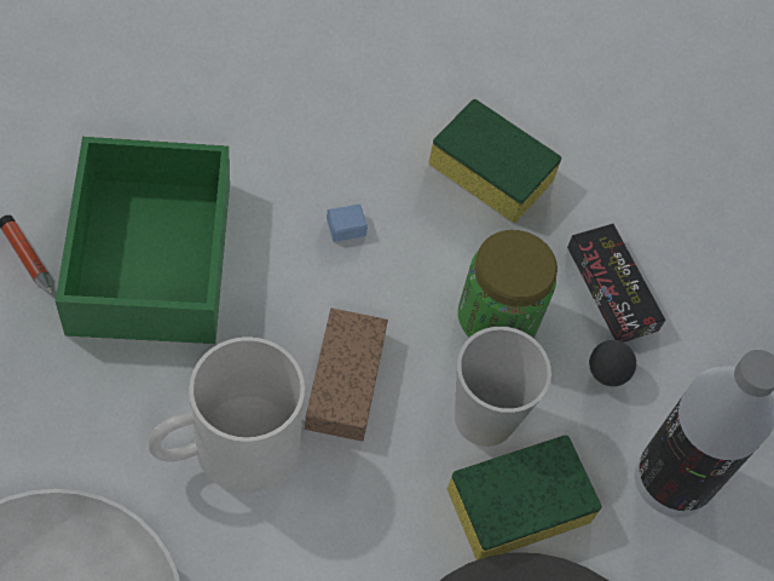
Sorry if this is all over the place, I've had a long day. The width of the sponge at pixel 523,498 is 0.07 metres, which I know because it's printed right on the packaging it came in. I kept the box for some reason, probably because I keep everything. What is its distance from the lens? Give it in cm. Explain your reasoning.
Physical span ≈ 7.0 cm (your figure)
Edge pixels: (509, 454), (539, 540)
Apparent span = √((539 - 509)² + (540 - 454)²) = 91 px
Focal length ≈ 1250 px
Distance = focal length · physical span / apparent span = 1250 · 7.0 / 91 = 96.2 cm
